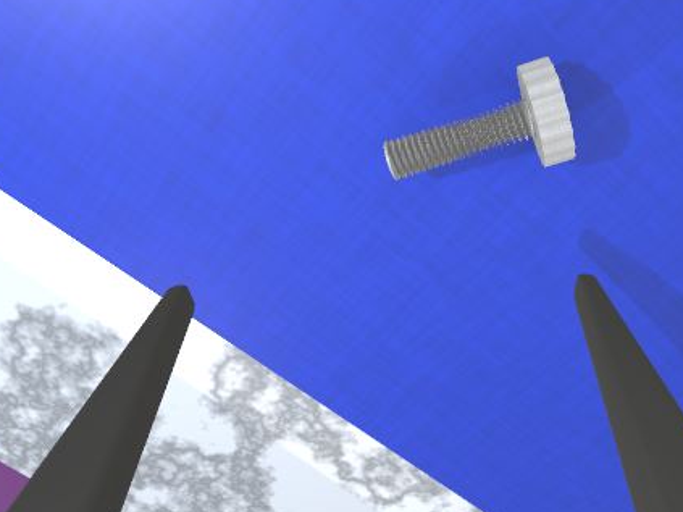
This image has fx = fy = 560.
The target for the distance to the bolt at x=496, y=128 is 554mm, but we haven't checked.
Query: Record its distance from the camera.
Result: 245mm.
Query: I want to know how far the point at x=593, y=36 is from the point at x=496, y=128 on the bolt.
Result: 67mm.
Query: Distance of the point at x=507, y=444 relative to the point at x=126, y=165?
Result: 290mm.
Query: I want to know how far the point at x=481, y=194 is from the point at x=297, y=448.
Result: 222mm.
